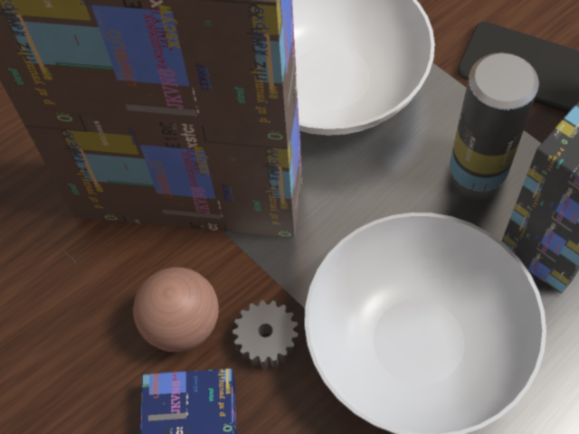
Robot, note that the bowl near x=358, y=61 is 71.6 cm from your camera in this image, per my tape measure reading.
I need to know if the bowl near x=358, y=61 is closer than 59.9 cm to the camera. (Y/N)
N
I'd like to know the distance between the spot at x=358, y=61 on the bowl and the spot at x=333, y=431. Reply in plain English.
Straight line: 29.9 cm.
